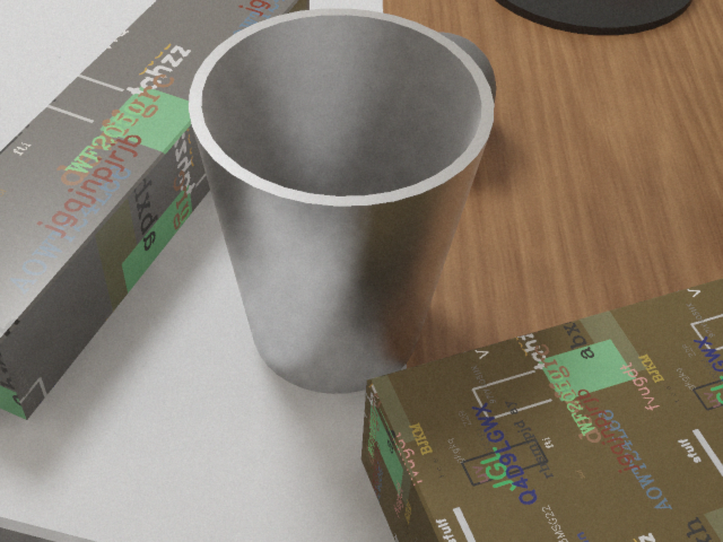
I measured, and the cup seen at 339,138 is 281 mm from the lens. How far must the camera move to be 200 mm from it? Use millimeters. It works out to 81 mm.
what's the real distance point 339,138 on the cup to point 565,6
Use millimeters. It comes to 166 mm.
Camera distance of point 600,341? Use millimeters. It's 250 mm away.
